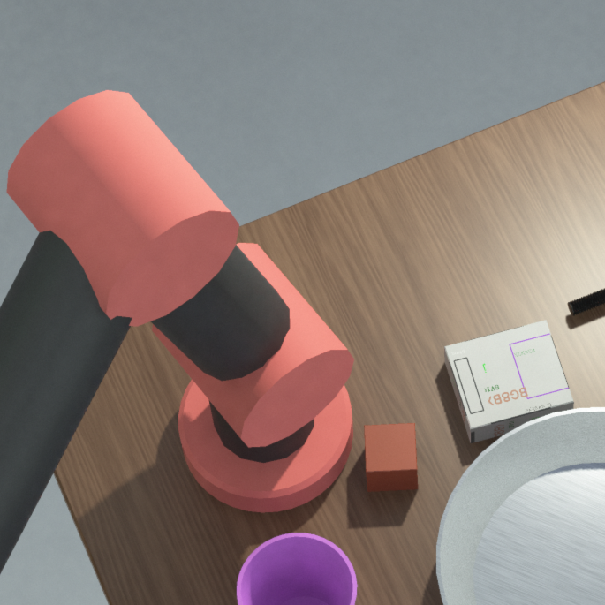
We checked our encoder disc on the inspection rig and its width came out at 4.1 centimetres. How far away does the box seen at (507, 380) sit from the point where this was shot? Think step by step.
Physical span: about 8.4 cm
Endpoints: (455, 396), (560, 363)
Span in the image = sqrt((560 - 455)^2 + (396 - 363)^2) = 110 px
Focal length: about 2870 px
Depth = focal length * physical span / span in the image = 2870 * 8.4 / 110 = 219.2 cm
